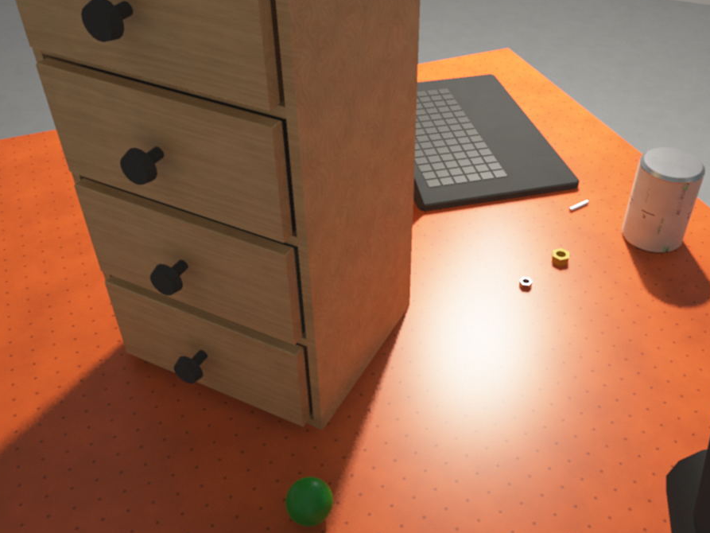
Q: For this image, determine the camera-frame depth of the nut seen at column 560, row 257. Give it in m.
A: 0.887
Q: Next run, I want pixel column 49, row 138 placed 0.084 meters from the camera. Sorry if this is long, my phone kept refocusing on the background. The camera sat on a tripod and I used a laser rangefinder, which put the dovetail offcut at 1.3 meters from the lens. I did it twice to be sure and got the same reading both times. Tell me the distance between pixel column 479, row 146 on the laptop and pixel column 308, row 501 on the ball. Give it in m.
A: 0.624
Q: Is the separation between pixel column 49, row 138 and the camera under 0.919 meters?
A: no
